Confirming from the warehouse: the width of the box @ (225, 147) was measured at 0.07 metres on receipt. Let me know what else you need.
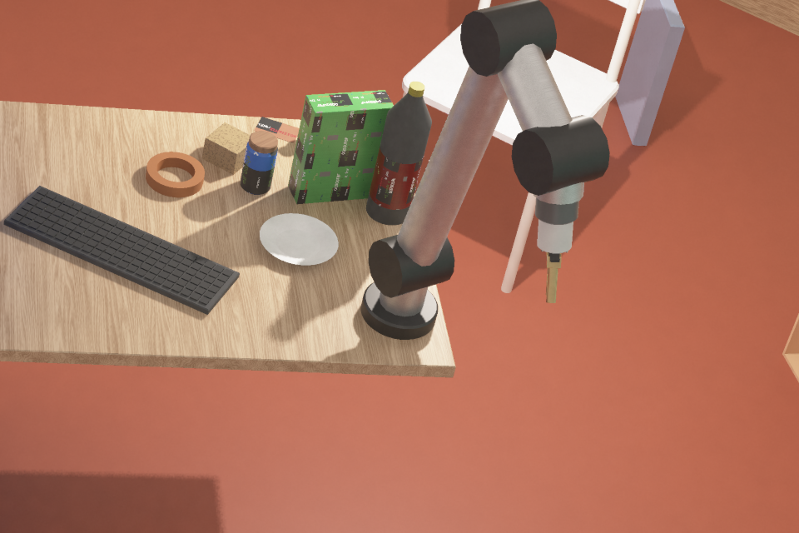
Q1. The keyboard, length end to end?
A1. 0.36 metres

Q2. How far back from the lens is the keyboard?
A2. 3.43 metres

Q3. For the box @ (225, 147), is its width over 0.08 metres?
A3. nope

